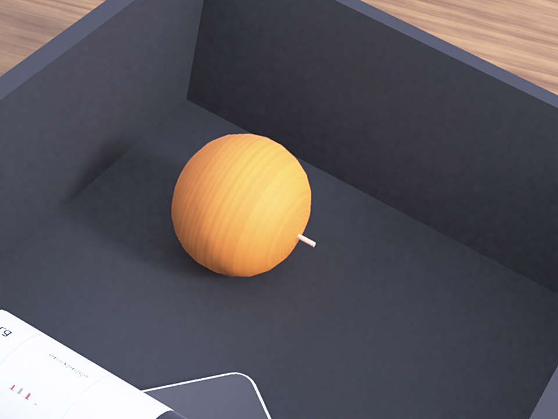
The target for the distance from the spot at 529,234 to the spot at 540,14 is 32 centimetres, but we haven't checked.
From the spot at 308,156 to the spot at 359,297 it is 11 centimetres.
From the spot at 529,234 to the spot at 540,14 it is 29 centimetres.
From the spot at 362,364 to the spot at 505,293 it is 11 centimetres.
